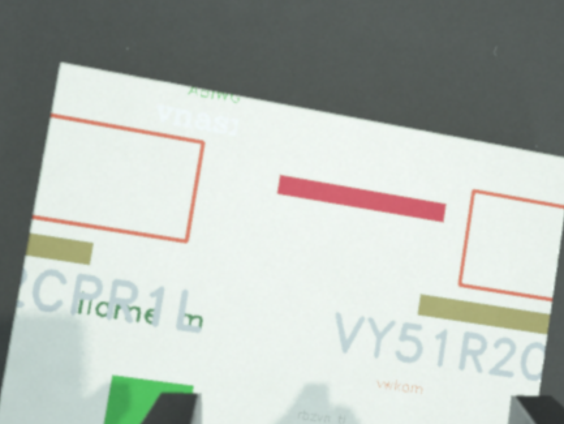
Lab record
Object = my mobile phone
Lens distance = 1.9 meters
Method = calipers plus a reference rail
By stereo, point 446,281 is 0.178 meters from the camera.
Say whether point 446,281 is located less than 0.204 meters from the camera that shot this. yes
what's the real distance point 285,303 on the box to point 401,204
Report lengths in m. It comes to 0.046 meters.
